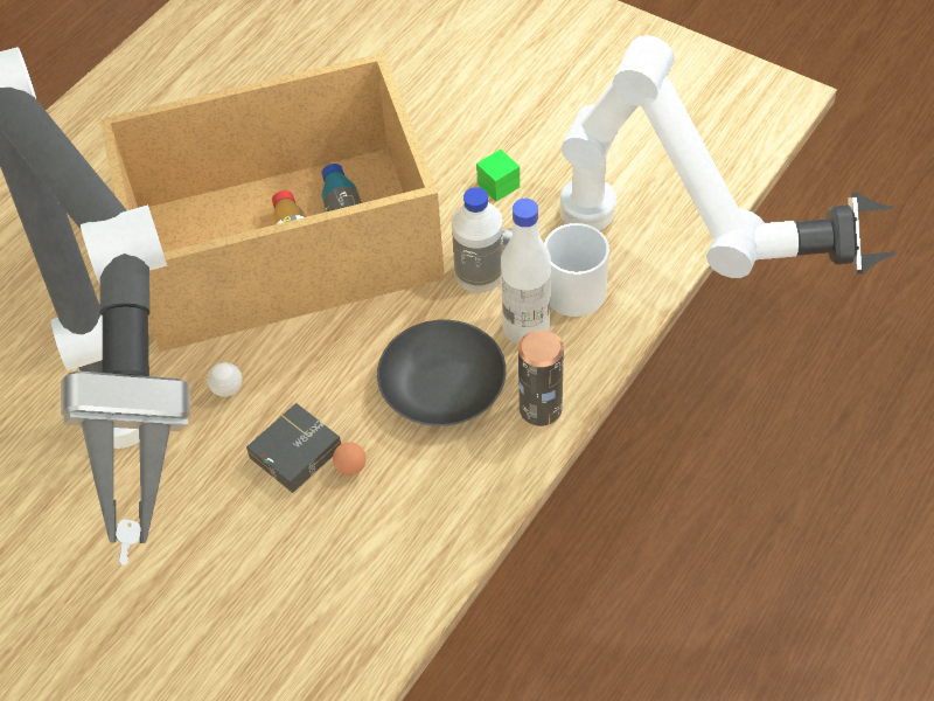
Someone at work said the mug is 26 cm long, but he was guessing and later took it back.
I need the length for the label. About 12 cm
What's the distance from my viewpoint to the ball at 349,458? About 176 cm
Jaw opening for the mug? About 7 cm
